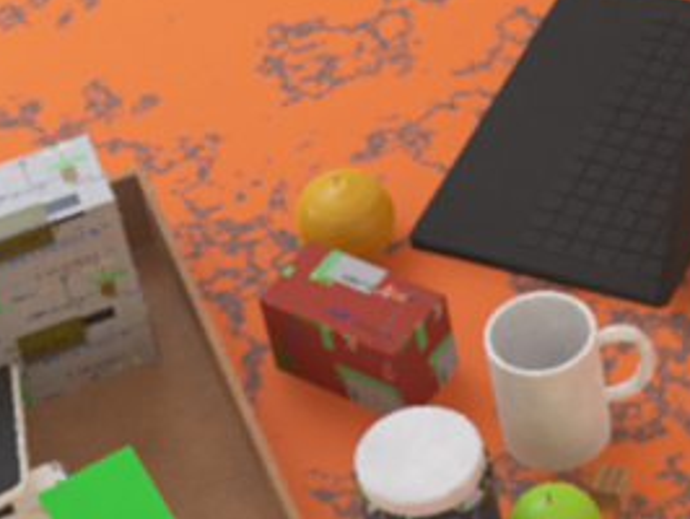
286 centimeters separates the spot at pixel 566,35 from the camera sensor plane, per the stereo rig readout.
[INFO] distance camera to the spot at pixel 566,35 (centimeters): 286
